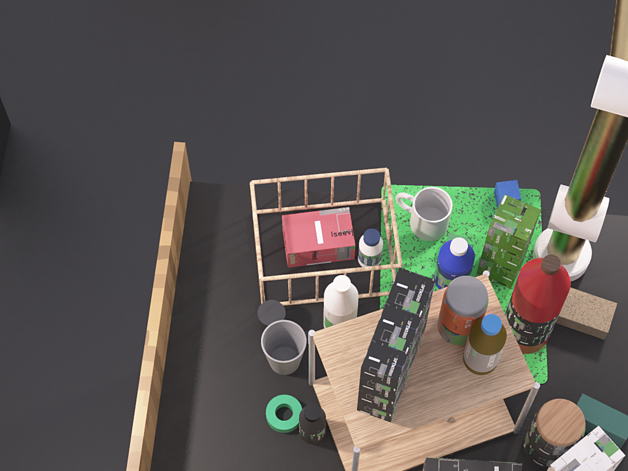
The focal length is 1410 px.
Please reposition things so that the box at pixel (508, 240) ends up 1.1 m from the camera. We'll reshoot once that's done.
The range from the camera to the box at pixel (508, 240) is 2.4 m.
